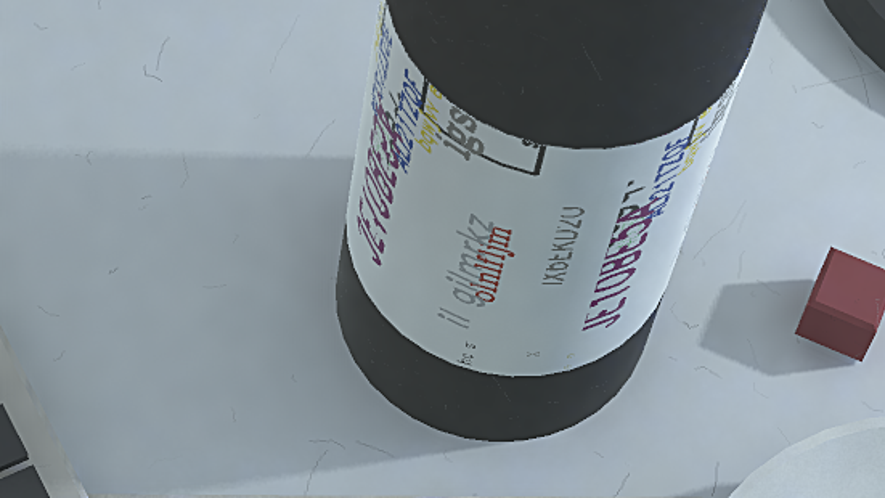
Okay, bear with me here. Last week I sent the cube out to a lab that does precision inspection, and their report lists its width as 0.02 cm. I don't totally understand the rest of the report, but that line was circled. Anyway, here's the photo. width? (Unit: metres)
0.02 cm can't be right. It looks like about 0.02 m.
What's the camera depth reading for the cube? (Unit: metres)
The camera is 0.797 m from the cube.
